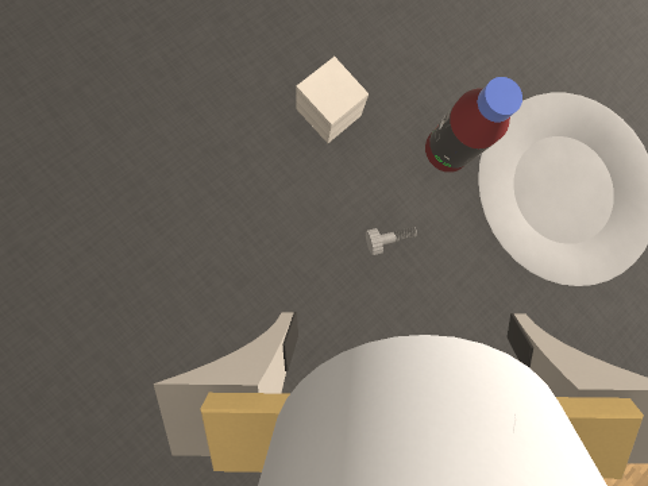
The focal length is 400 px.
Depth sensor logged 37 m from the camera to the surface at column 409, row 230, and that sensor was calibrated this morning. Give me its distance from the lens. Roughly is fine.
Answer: It looks closer to 37 cm, so I'd double-check that 37 m.
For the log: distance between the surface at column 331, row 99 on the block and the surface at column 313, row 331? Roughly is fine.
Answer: 21 cm.
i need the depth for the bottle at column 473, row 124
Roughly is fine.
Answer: 31 cm.
